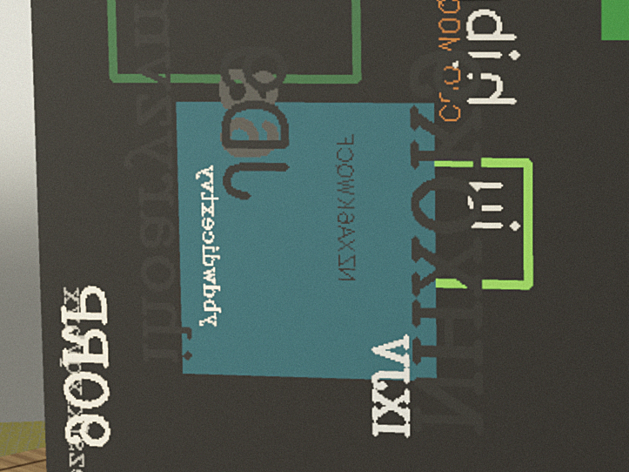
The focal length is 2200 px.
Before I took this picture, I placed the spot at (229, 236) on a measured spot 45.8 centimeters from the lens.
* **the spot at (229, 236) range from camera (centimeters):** 45.8
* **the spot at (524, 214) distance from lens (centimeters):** 44.4
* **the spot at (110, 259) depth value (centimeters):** 46.5
